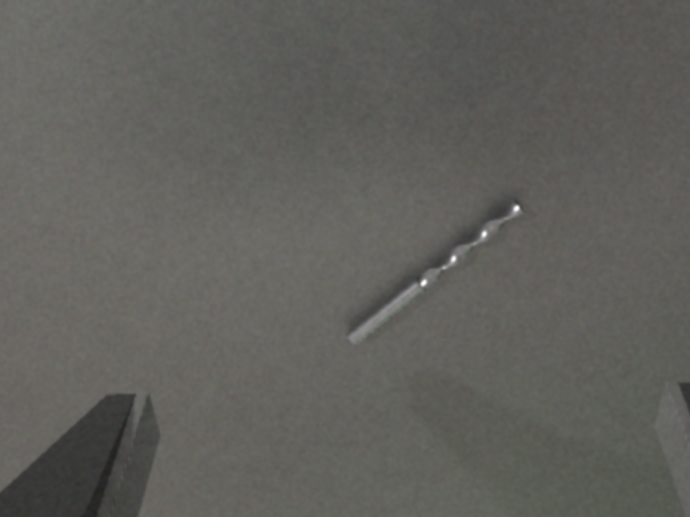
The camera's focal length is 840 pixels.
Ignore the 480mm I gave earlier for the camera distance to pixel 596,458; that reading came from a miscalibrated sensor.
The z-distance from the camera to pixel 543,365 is 194mm.
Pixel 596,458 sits 213mm from the camera.
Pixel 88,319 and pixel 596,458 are 128mm apart.
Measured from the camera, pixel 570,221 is 169mm away.
